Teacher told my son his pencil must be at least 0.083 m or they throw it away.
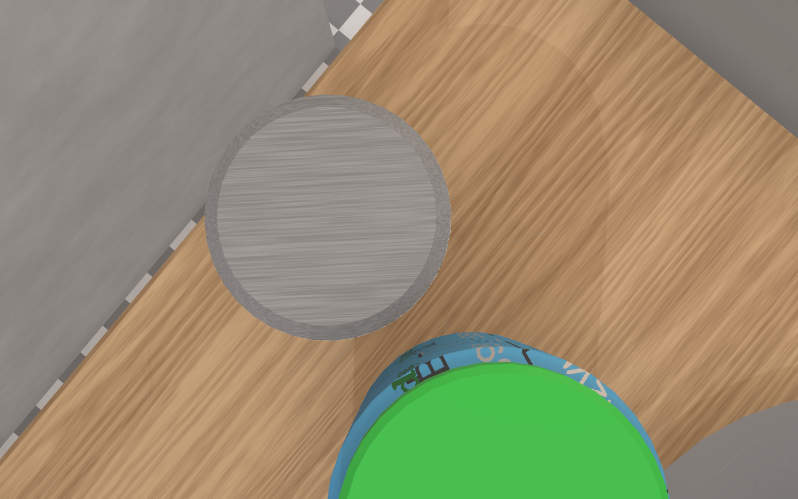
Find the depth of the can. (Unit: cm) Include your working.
Physical span: about 6.5 cm
Edge pixels: (236, 135), (418, 299)
Span in the image = sqrt((418 - 236)^2 + (299 - 135)^2) = 245 px
Focal length: about 1170 px
Depth = focal length * physical span / span in the image = 1170 * 6.5 / 245 = 31.0 cm
